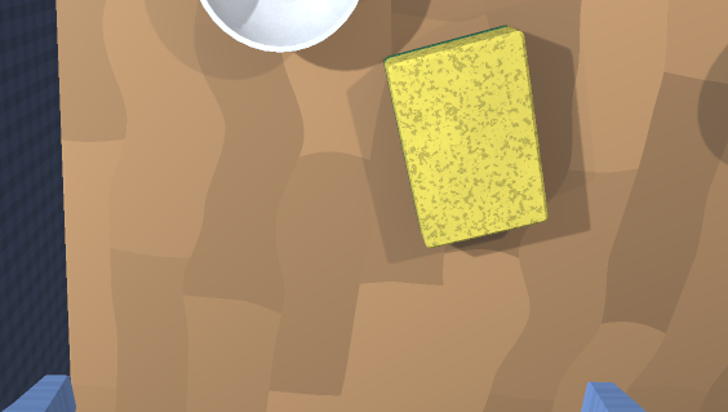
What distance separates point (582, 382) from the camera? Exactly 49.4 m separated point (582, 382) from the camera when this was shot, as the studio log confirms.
It looks closer to 49.4 centimetres, so I'd double-check that 49.4 m.
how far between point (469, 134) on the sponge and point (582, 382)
Approx. 21.9 centimetres.
